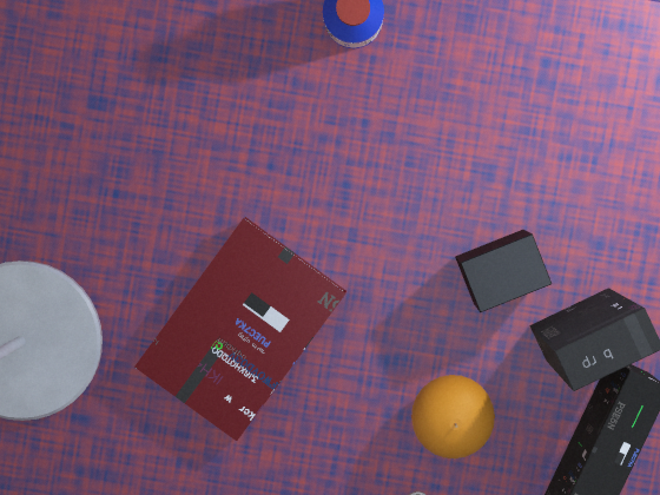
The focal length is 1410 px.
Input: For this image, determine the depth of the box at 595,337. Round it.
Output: 119 cm
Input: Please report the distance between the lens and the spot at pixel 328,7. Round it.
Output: 126 cm
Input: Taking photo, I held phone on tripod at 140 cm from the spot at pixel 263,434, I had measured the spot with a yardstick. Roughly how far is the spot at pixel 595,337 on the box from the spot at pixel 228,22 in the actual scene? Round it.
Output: 47 cm
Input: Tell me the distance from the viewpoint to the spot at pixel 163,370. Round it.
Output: 137 cm
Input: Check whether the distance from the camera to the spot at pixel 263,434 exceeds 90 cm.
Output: Yes
